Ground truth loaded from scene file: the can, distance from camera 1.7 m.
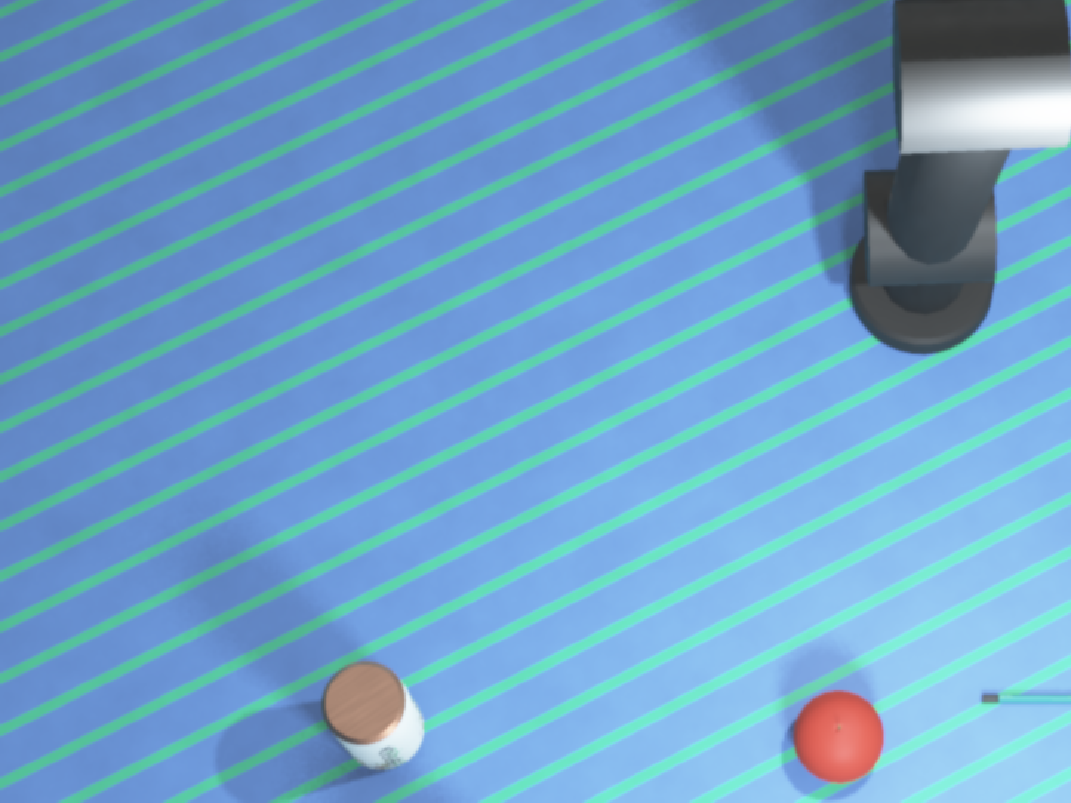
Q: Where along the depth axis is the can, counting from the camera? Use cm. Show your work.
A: Depth = 170.0 cm (as stated)
So the depth is 170.0 cm.
